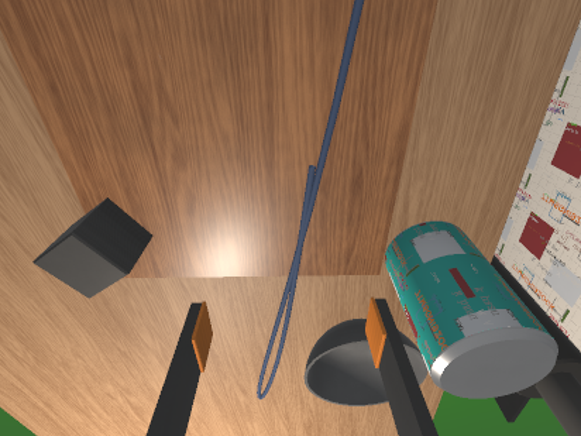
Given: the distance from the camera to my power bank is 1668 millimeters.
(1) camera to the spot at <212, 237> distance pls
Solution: 262 millimeters
